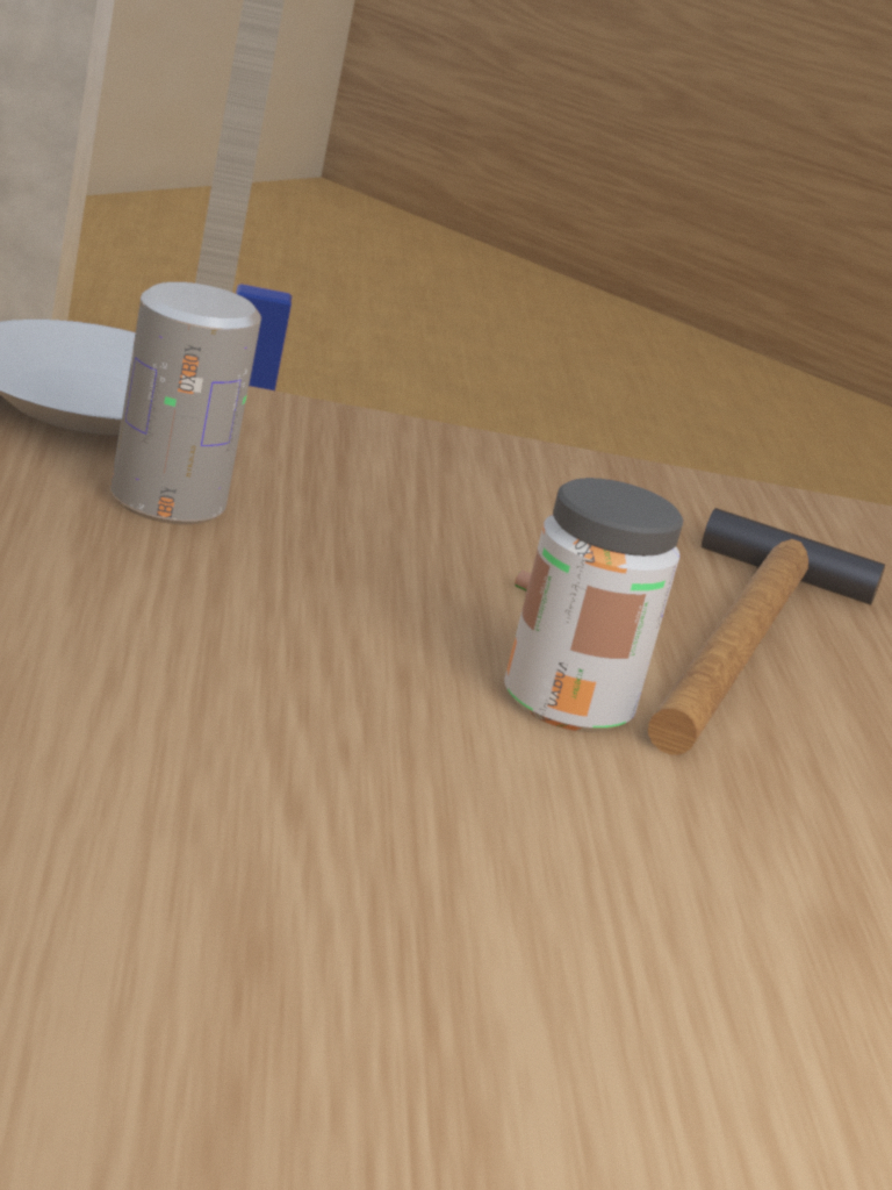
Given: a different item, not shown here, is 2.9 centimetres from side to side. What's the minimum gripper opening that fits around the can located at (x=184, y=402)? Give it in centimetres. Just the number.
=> 6.5
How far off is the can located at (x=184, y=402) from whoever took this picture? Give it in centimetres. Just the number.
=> 112.8
